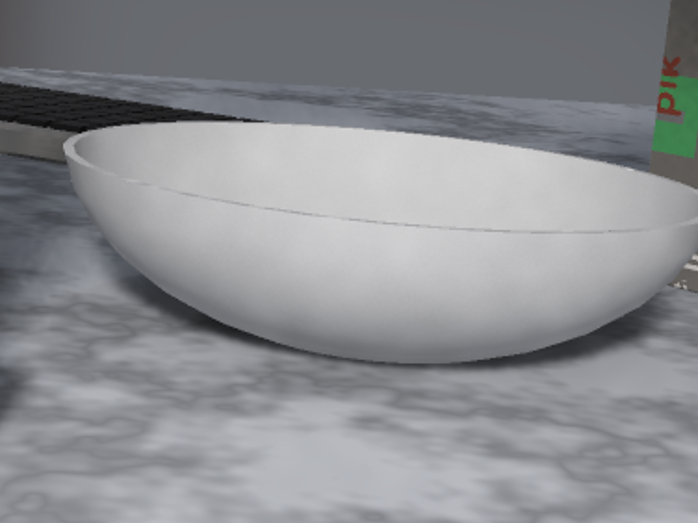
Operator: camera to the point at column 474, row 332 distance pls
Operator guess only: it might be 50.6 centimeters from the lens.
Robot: 41.4 centimeters
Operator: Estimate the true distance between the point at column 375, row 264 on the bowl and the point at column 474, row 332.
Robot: 3.8 centimeters
